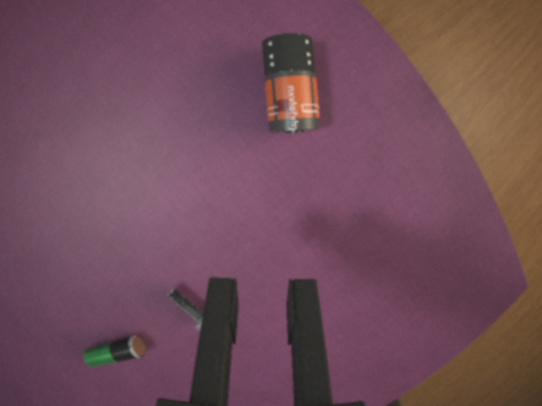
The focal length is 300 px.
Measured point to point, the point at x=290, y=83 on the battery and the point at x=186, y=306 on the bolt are 18 centimetres apart.
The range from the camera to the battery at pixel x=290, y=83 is 16.8 centimetres.
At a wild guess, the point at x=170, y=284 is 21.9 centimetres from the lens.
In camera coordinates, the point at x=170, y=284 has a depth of 23.2 centimetres.
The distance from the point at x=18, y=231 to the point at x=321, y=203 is 28.6 centimetres.
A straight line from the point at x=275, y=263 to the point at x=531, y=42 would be 172.3 centimetres long.
